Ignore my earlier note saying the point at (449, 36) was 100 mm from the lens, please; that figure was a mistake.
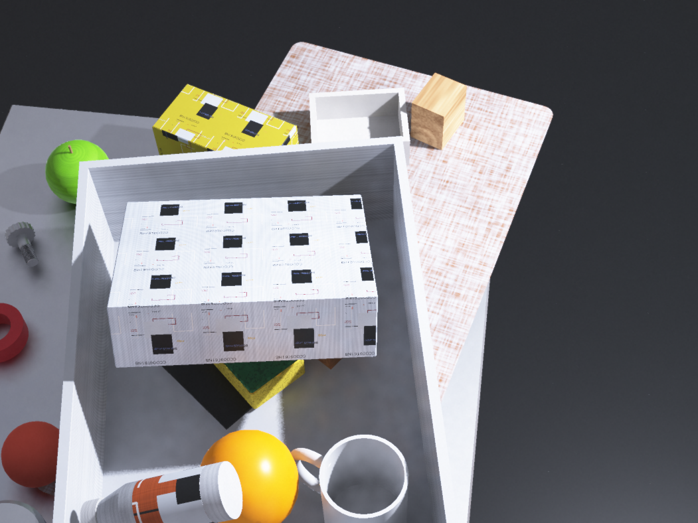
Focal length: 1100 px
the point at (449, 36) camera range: 2264 mm
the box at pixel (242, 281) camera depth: 876 mm
